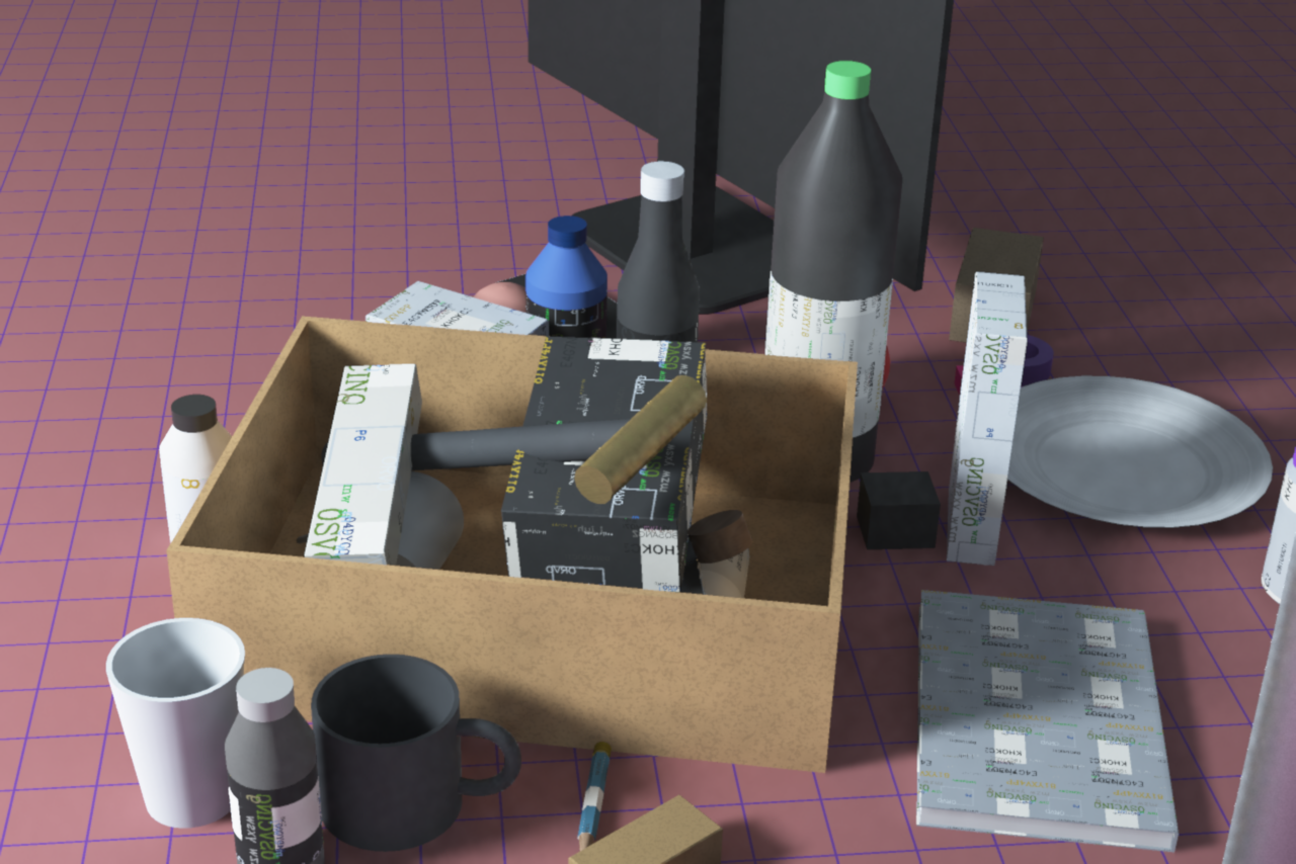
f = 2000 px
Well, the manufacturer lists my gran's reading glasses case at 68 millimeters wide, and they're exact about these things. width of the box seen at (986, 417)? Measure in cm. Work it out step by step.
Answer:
Distance ≈ 134.9 cm
Edge pixels: (958, 415), (1015, 422)
Size in the image = √((1015 - 958)² + (422 - 415)²) = 57 px
Actual size = distance · size in the image / focal length = 134.9 · 57 / 2000 = 3.8 cm
